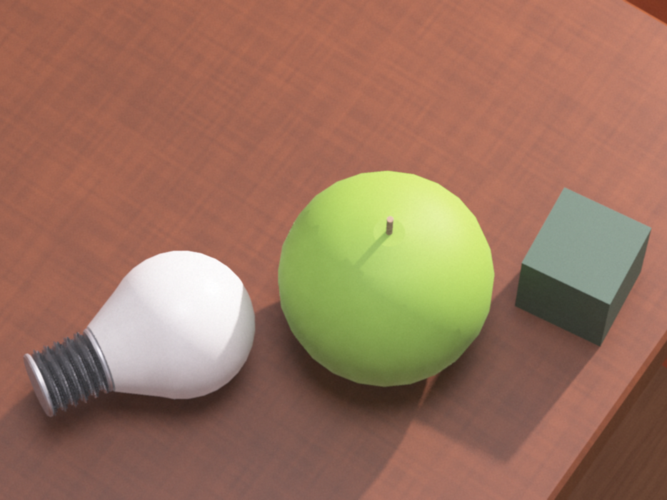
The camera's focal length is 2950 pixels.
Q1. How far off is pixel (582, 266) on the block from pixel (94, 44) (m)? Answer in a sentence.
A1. From pixel (582, 266) on the block to pixel (94, 44) it is 0.225 m.

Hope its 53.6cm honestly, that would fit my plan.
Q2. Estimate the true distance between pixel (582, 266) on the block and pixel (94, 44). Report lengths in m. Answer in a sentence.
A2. Pixel (582, 266) on the block and pixel (94, 44) are 0.225 m apart.

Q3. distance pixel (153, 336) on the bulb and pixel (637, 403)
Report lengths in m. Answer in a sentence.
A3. The distance from pixel (153, 336) on the bulb to pixel (637, 403) is 0.969 m.

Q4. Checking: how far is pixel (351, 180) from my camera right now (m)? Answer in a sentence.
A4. In camera coordinates, pixel (351, 180) has a depth of 1.085 m.

